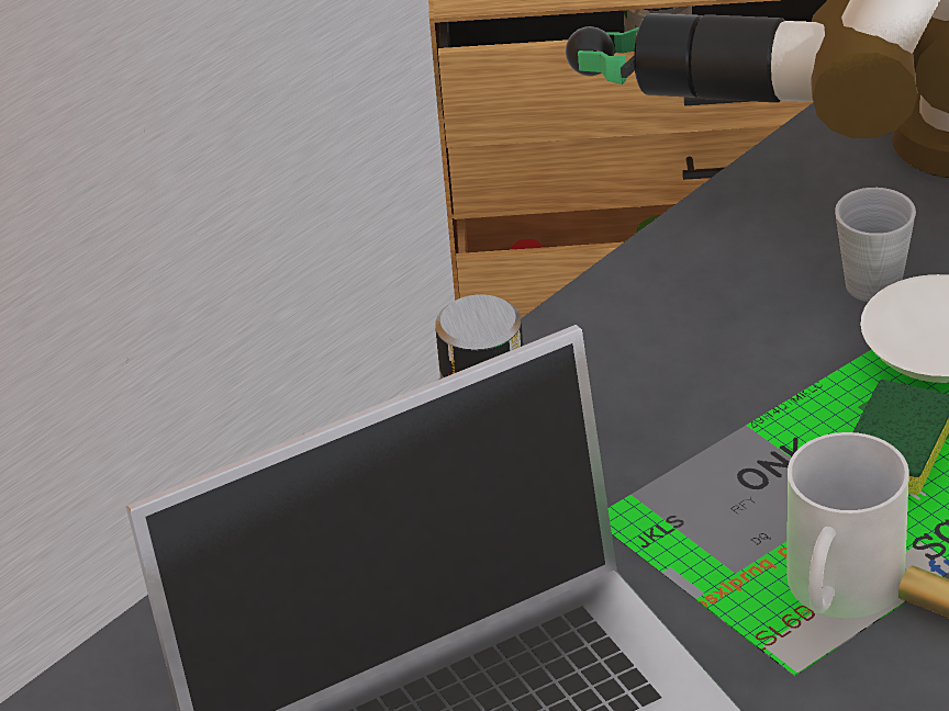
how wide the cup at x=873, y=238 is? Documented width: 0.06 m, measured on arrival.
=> From what you told me, 0.06 m.
